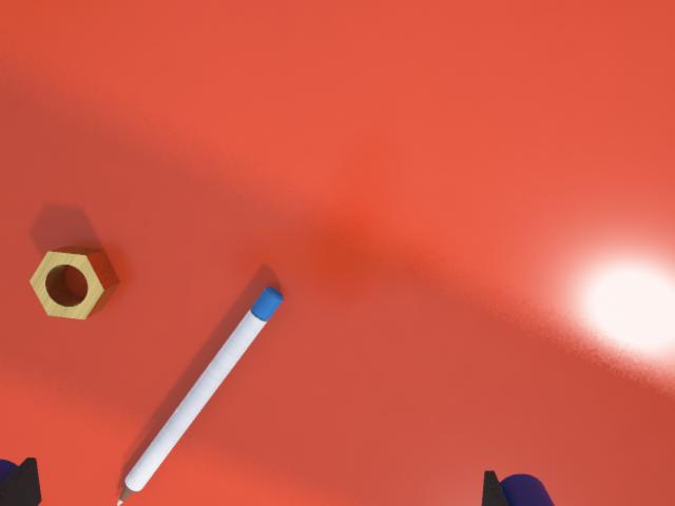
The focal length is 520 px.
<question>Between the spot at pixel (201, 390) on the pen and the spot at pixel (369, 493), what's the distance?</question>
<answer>approx 8.5 centimetres</answer>
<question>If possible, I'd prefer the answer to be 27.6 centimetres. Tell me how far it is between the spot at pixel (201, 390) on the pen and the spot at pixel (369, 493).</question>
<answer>The distance is about 8.5 centimetres.</answer>
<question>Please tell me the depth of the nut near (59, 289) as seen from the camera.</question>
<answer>Depth: 20.9 centimetres.</answer>
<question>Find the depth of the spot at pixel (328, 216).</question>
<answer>The depth is 20.4 centimetres.</answer>
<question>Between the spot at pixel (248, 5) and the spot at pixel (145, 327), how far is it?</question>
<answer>About 13.3 centimetres apart.</answer>
